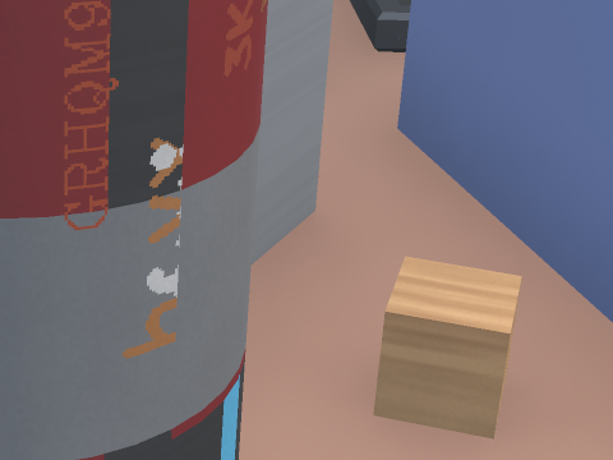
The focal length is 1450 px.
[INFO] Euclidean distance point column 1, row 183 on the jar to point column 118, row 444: 4.1 cm
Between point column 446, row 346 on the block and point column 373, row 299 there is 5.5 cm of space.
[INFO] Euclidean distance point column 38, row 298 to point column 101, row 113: 2.4 cm
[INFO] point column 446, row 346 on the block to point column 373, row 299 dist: 5.5 cm
